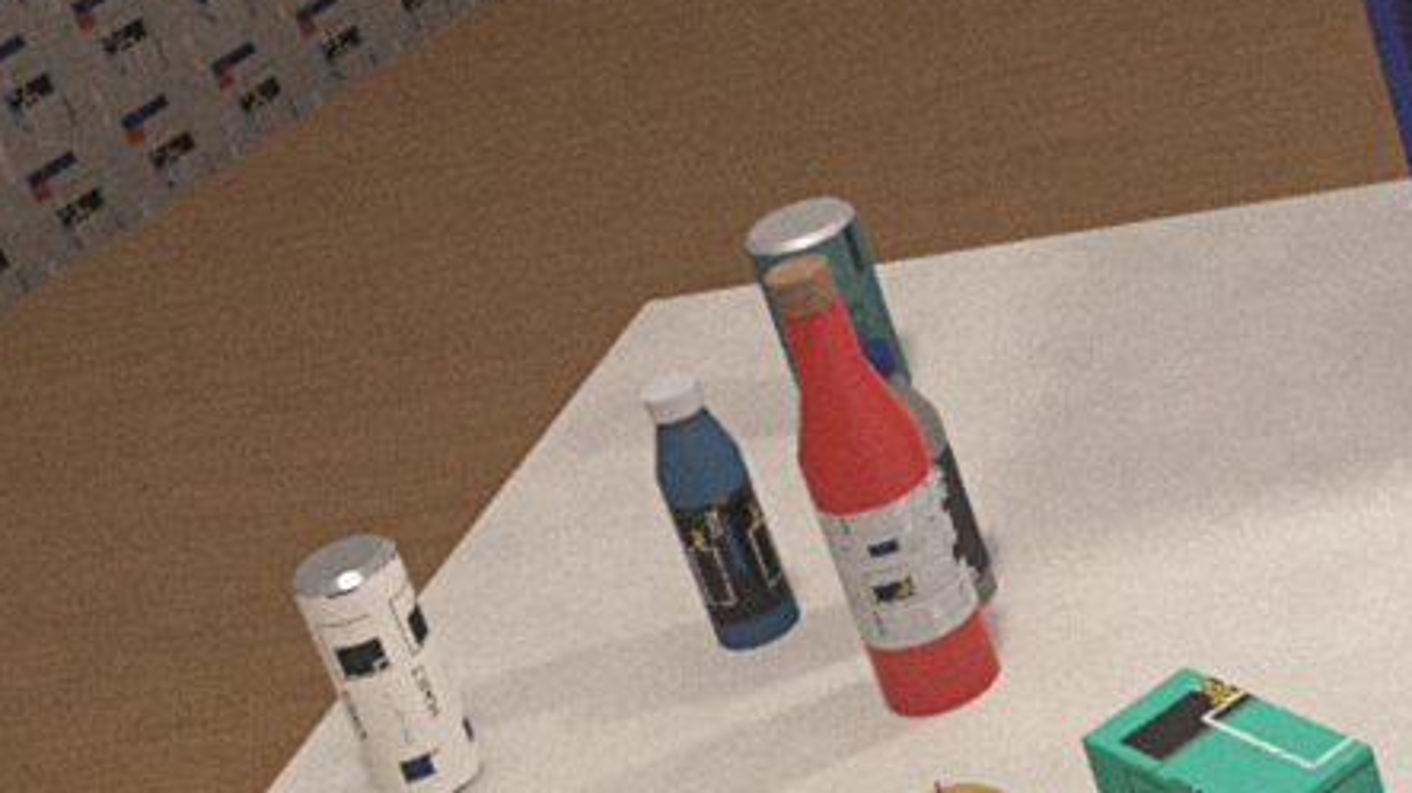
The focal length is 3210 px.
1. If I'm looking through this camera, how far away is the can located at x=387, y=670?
1.58 metres.
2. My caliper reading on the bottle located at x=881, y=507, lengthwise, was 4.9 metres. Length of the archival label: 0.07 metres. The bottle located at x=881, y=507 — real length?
I think there's been a mix-up: it looks like 0.24 metres, not 4.9 metres.
